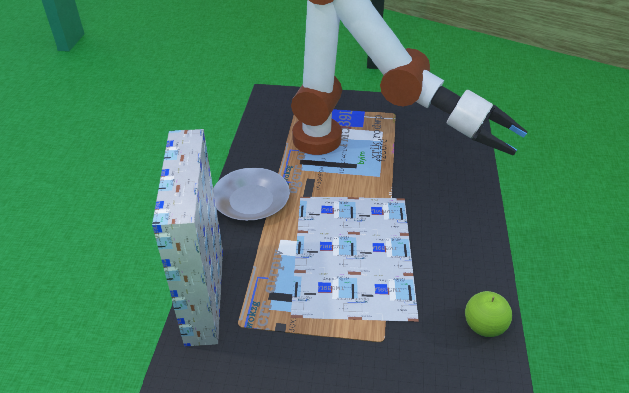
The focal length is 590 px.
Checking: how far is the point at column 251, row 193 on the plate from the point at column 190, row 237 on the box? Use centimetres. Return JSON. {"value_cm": 42.8}
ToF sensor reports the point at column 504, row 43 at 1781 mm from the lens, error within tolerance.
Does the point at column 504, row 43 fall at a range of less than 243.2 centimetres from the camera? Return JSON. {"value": true}
